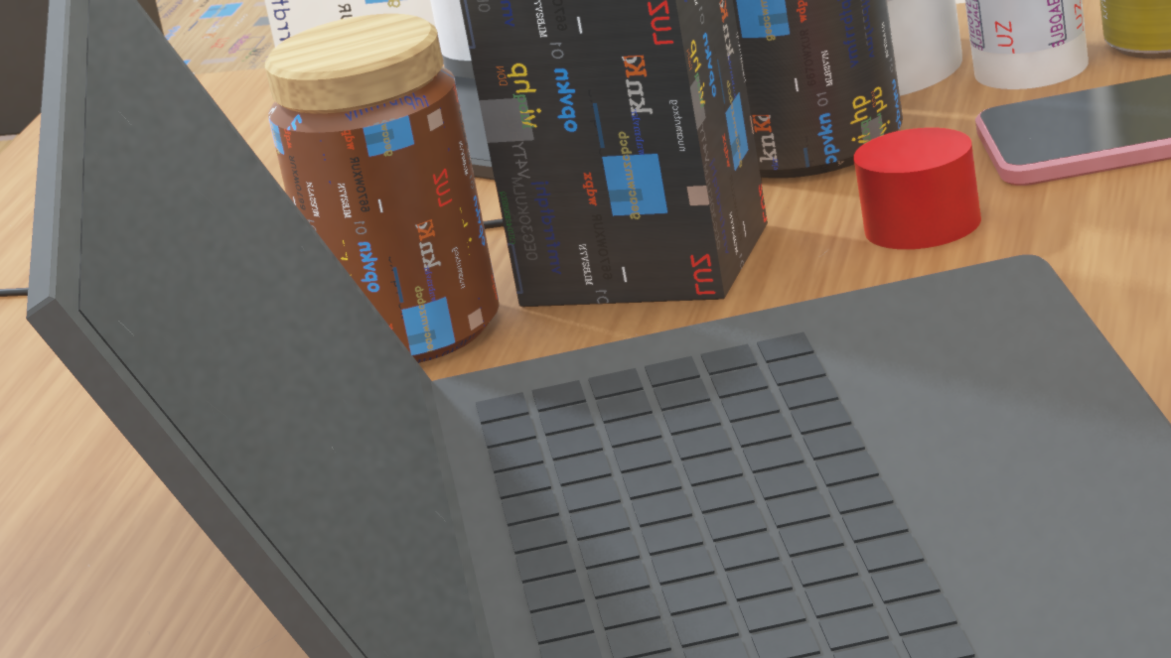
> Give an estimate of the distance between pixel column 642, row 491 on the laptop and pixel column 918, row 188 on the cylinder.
Approx. 21.1 centimeters.
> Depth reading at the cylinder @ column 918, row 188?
Approx. 109.3 centimeters.
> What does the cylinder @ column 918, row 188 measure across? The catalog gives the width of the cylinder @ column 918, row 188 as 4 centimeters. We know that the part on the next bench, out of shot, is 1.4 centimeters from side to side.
4 centimeters.
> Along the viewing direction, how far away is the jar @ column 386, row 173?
Approx. 102.1 centimeters.
